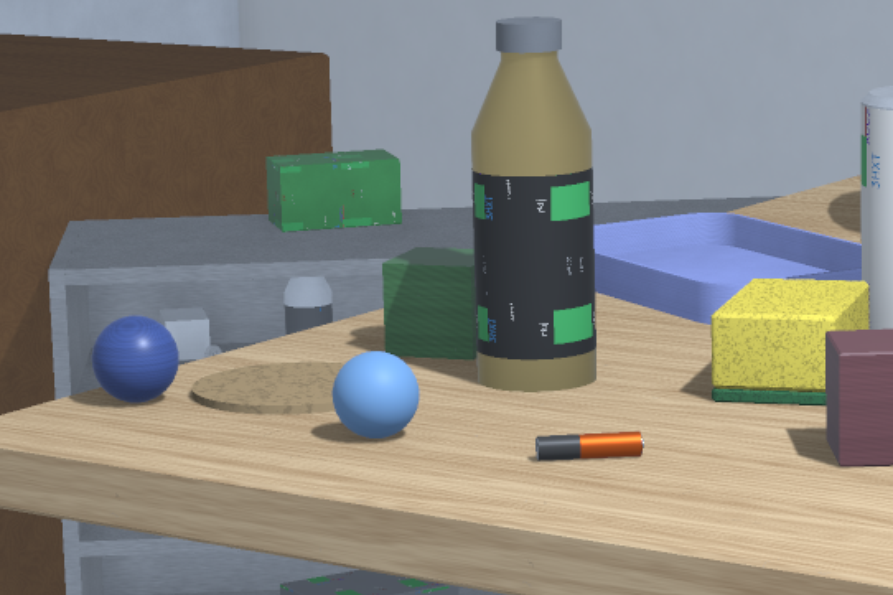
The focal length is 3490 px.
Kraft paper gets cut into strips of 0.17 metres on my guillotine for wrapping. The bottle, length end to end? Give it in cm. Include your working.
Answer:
Distance: about 158.3 cm
Opposite edges: (528, 17), (537, 391)
Size in pixels = sqrt((537 - 528)^2 + (391 - 17)^2) = 374 px
Actual size = distance * size in pixels / focal length = 158.3 * 374 / 3490 = 17.0 cm
